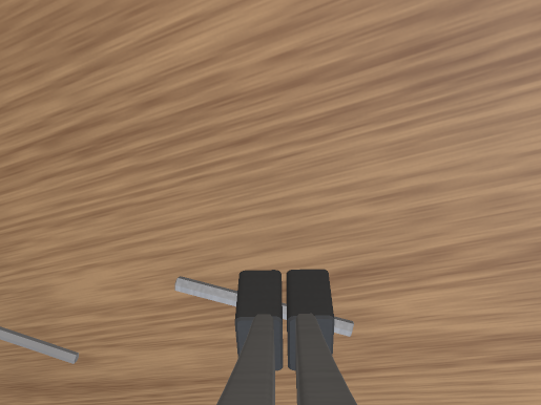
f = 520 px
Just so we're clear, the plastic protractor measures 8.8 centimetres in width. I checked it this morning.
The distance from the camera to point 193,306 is 17.2 centimetres.
